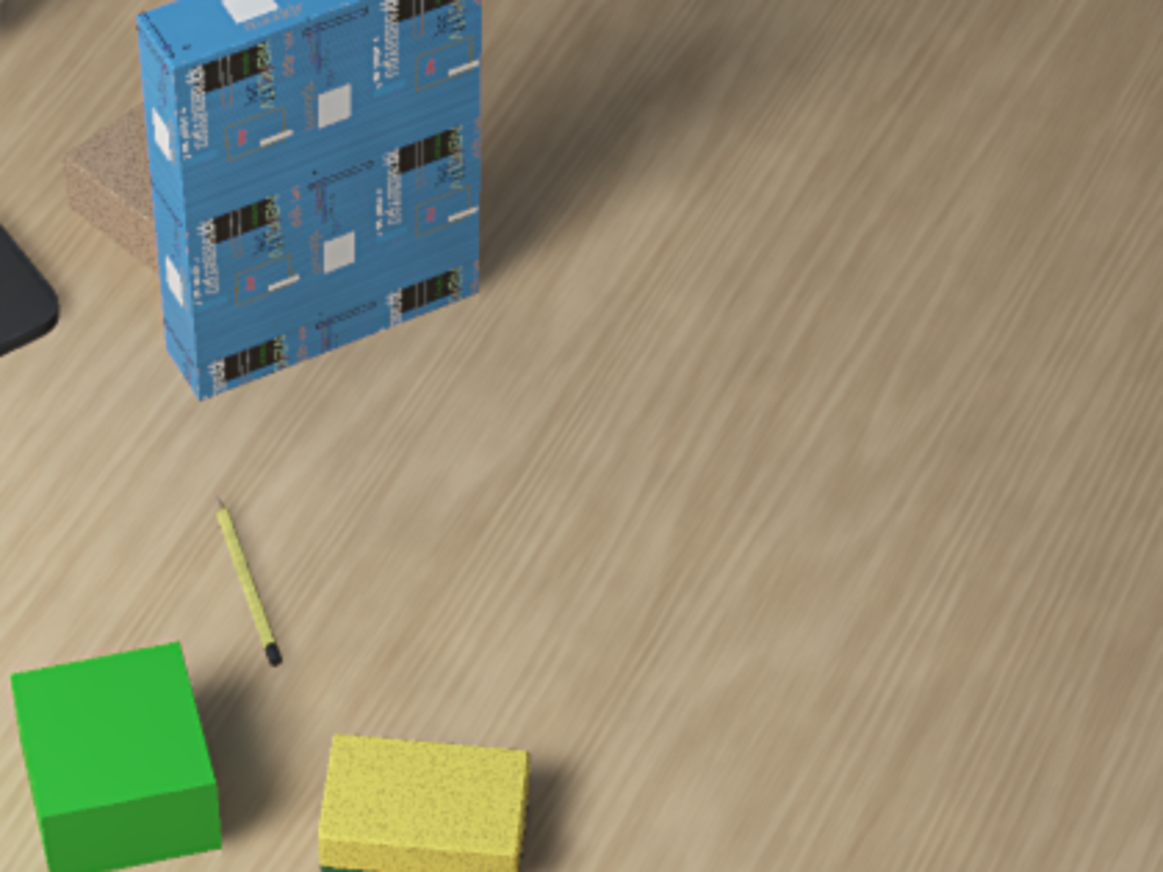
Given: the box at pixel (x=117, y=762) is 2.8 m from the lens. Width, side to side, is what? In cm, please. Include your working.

Depth = 280.0 cm (as stated)
Endpoints: (27, 779), (204, 743)
Apparent size = √((204 - 27)² + (779 - 743)²) = 181 px
Focal length ≈ 3660 px
Real size = depth × apparent size / focal length = 280.0 × 181 / 3660 = 13.8 cm
